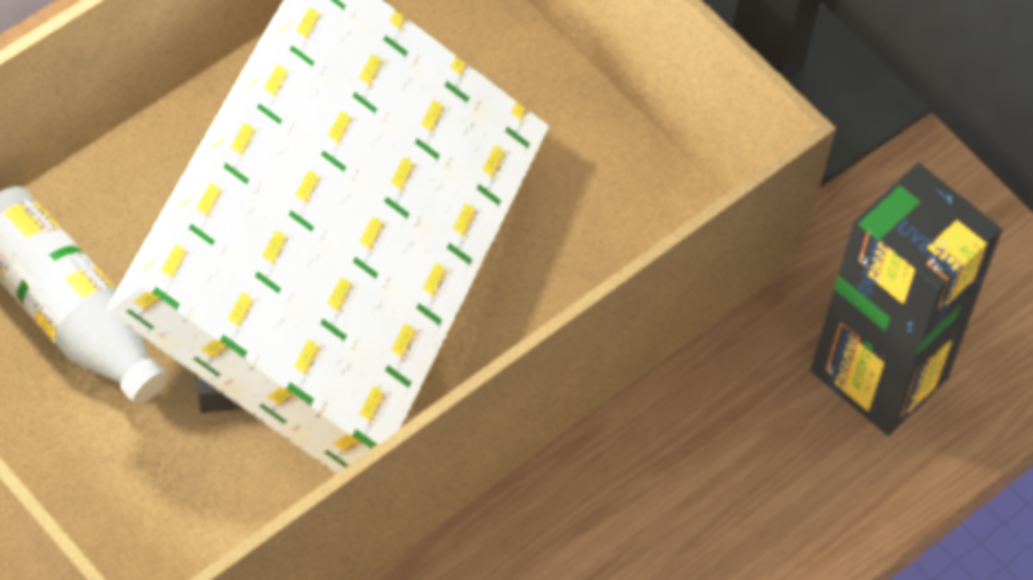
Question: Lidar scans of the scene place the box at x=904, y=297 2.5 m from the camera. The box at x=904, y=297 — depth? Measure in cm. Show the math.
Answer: Depth ≈ 250.0 cm (your figure)
No estimate is needed, so the answer is 250.0 cm.
